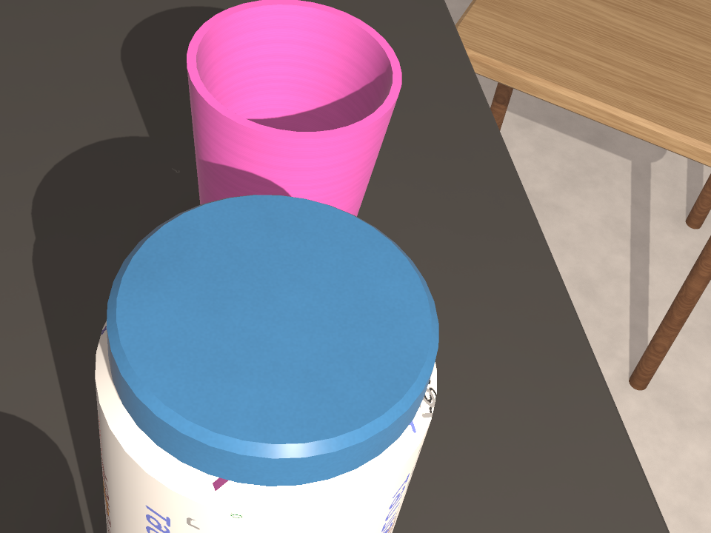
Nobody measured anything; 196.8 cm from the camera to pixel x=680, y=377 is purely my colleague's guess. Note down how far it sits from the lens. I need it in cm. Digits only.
162.9
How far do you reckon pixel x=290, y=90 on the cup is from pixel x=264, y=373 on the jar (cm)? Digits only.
18.9
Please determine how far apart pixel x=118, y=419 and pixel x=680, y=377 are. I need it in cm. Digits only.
150.4
